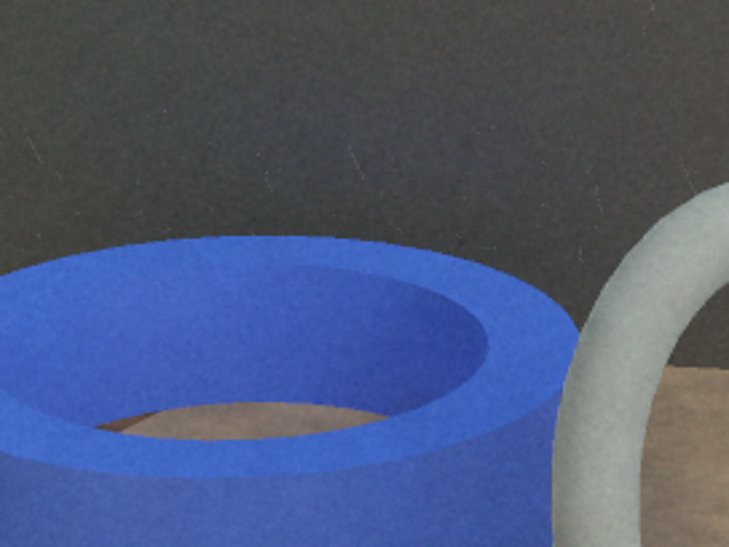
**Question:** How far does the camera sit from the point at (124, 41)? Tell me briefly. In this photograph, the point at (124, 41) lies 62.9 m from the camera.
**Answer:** 62.9 m can't be right. It looks like about 62.9 cm.

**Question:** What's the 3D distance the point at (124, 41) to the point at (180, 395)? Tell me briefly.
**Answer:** The distance is about 6.1 cm.

